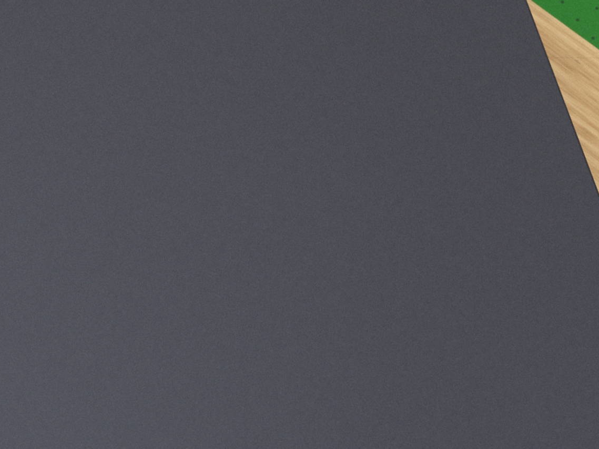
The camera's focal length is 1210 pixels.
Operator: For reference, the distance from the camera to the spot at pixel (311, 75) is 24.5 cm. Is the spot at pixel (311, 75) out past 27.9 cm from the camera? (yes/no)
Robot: No.
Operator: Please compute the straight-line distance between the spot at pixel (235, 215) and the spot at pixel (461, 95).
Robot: 5.2 cm.
